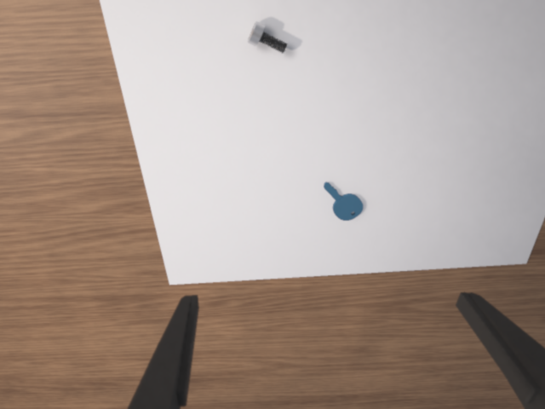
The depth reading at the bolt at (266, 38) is 255 mm.
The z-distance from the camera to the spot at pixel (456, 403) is 516 mm.
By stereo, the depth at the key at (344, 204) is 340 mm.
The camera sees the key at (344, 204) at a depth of 340 mm.
